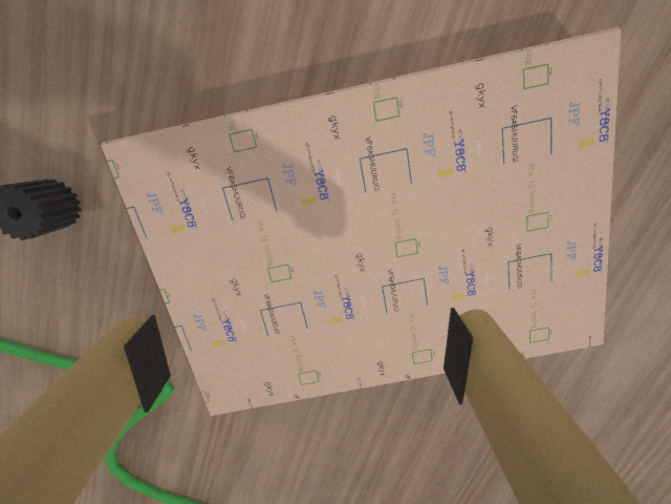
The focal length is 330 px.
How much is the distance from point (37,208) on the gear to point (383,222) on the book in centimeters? 15.2 cm
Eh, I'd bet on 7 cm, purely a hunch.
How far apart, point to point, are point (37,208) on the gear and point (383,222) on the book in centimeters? 15.2 cm
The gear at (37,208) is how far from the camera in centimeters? 14.6 cm
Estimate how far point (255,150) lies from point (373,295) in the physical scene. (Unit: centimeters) 8.6 cm
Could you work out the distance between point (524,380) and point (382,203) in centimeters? 9.3 cm
